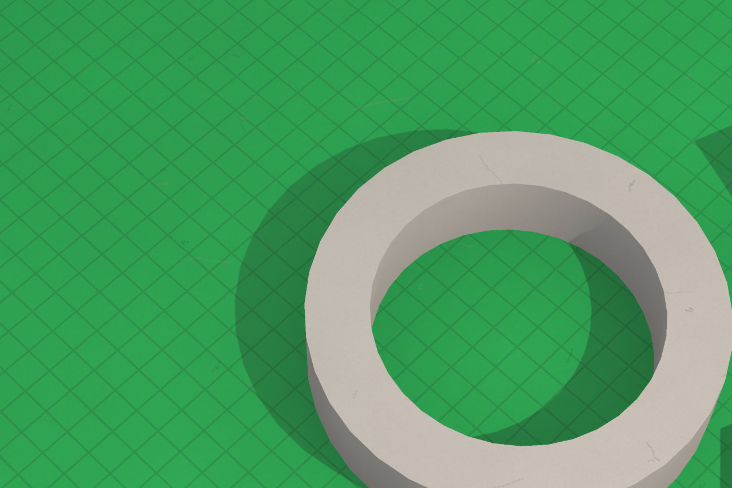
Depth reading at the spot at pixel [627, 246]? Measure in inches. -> 19.6
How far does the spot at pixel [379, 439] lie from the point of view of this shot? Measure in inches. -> 18.2
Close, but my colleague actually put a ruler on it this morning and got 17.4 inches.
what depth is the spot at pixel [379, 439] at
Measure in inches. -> 17.4
